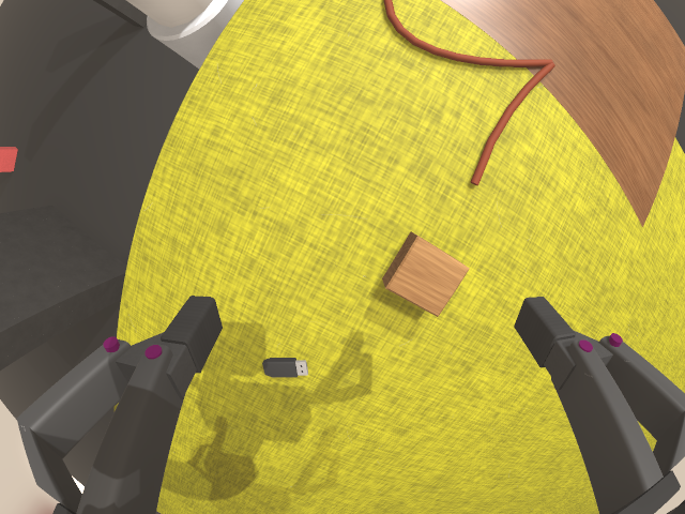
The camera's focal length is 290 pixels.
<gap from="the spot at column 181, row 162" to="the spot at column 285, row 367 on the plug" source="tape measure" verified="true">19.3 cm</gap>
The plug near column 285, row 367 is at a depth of 23.3 cm.
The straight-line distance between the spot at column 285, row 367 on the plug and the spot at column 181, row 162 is 19.3 cm.
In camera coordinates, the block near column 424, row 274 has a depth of 19.3 cm.
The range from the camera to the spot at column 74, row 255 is 85.9 cm.
